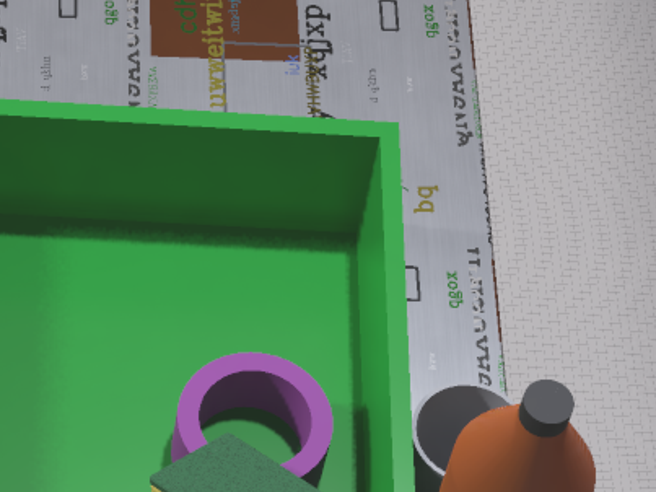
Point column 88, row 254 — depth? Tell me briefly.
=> It's about 6.9 ft away.
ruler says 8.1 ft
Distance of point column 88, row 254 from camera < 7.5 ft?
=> No.
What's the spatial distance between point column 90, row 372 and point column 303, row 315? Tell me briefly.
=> Straight line: 0.6 ft.
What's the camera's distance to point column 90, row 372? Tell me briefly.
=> Depth: 7.9 ft.
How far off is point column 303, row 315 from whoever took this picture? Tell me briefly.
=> The camera is 8.1 ft from point column 303, row 315.
